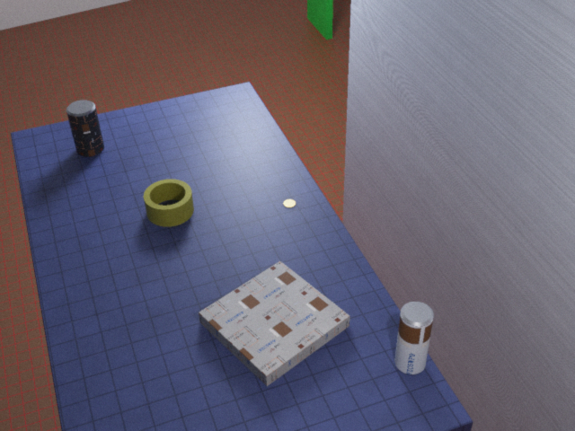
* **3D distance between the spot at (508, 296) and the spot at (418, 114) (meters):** 0.48
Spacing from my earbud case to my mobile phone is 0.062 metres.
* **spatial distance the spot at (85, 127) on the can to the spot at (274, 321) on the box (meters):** 0.7
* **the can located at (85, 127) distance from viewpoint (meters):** 1.71
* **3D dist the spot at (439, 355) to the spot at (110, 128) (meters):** 1.05
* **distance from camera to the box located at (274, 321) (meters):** 1.33
